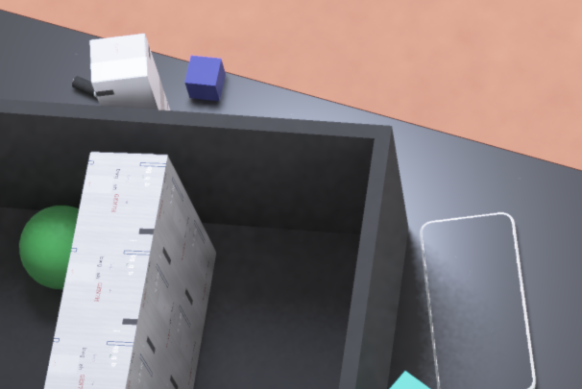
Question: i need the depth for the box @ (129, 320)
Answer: 178 cm

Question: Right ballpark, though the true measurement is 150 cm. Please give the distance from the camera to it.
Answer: 150 cm

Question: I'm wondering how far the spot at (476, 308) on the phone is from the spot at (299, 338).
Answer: 12 cm

